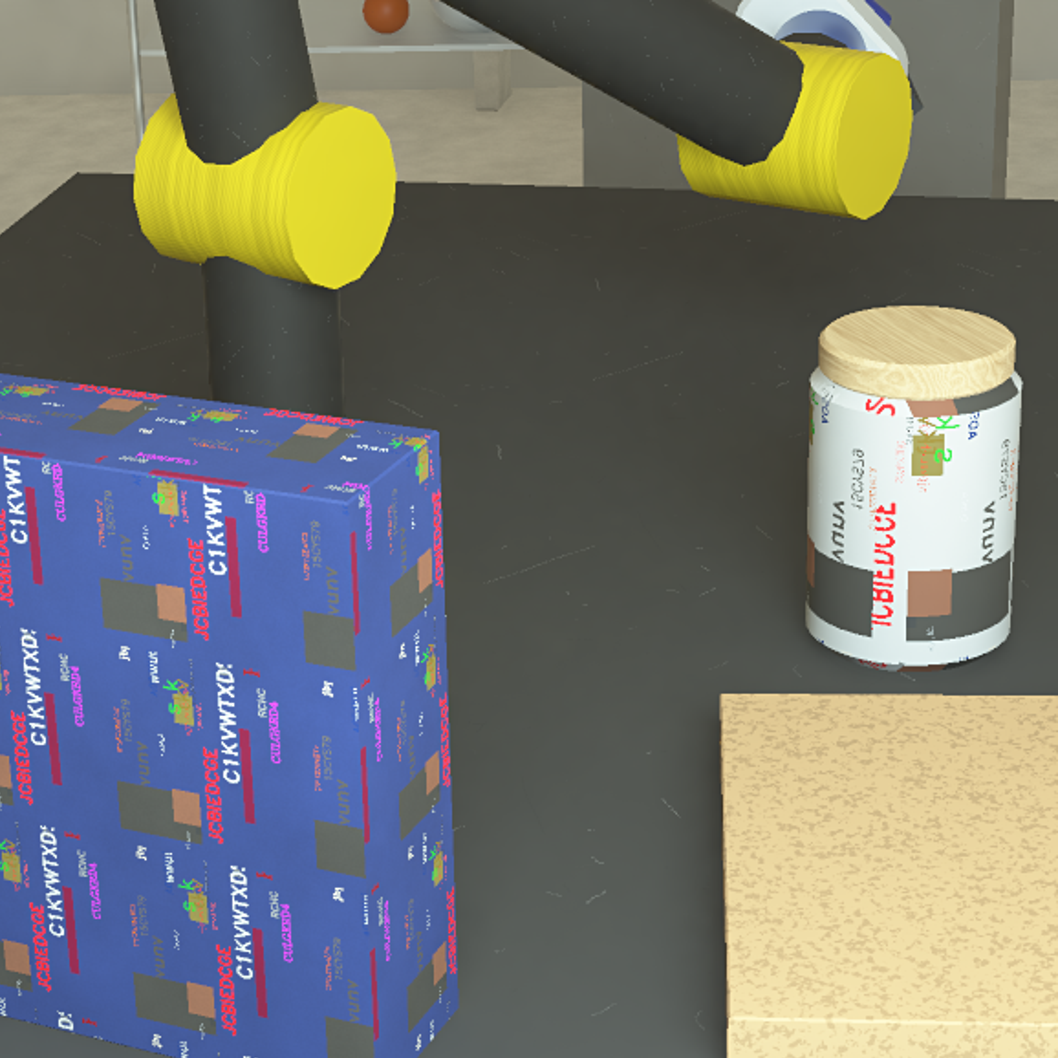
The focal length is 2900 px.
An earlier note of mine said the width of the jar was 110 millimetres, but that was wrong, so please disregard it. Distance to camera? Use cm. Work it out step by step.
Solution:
True size ≈ 8.3 cm
Edge pixels: (808, 486), (1016, 490)
Size in pixels = √((1016 − 808)² + (490 − 486)²) = 208 px
Depth = focal length × true size ÷ size in pixels = 2900 × 8.3 ÷ 208 = 115.7 cm
